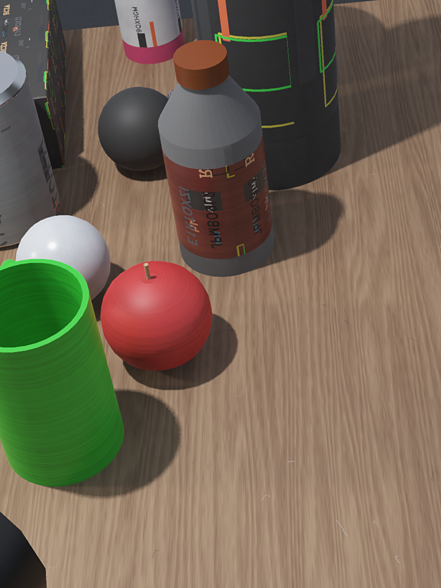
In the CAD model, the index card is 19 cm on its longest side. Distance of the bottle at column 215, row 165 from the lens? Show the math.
Actual span ≈ 14.7 cm
Edge pixels: (195, 41), (235, 275)
Apparent span = √((235 - 195)² + (275 - 41)²) = 237 px
Focal length ≈ 1180 px
Depth = focal length · actual span / apparent span = 1180 · 14.7 / 237 = 73.2 cm
